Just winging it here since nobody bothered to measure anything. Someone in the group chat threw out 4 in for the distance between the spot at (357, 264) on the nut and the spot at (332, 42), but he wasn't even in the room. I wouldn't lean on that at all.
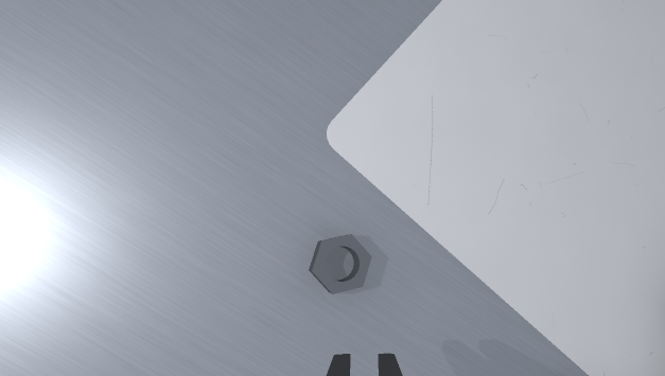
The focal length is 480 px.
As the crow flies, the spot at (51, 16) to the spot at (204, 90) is 3 in.
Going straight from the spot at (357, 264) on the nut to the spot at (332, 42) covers 5 in.
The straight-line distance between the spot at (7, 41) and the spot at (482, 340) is 11 in.
